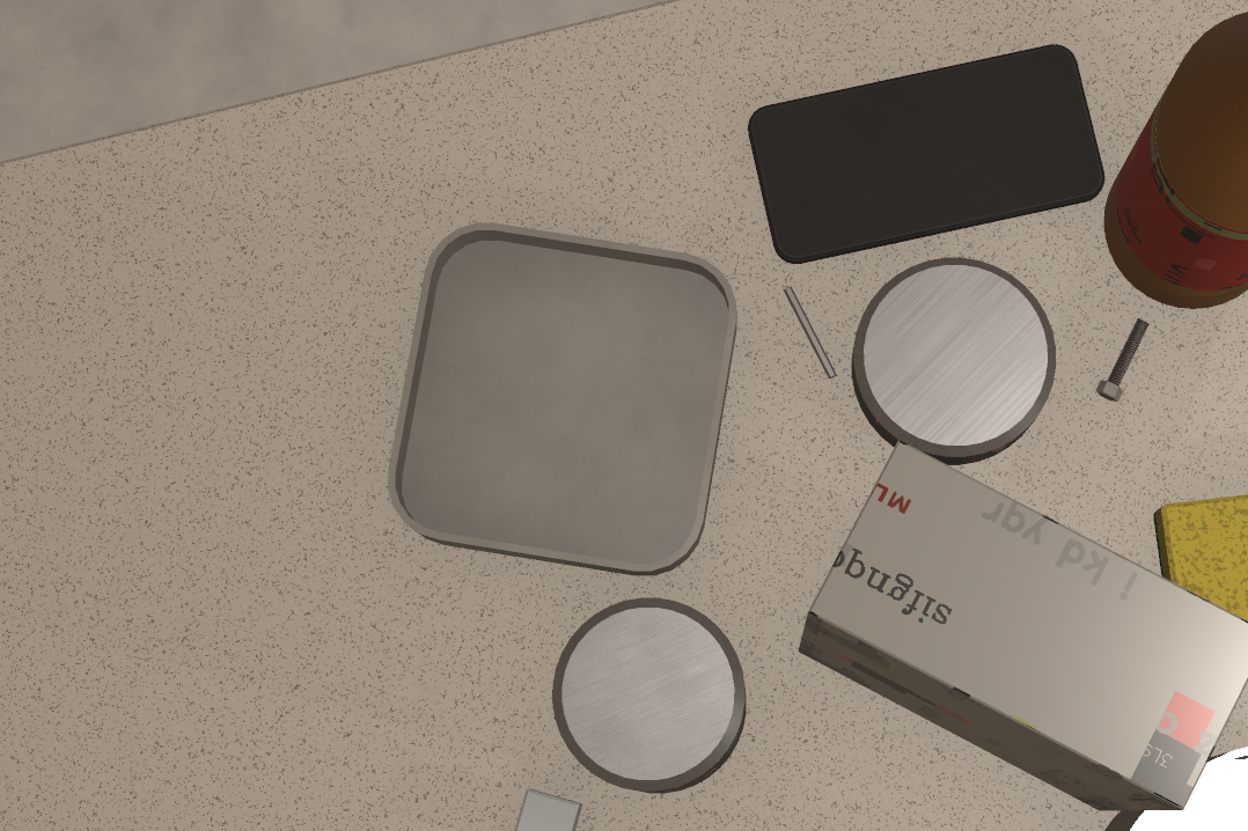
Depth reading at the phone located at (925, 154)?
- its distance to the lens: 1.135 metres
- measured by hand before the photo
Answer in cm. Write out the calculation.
Depth: about 113.5 cm (from the question)
No estimate is needed, so the answer is 113.5 cm.
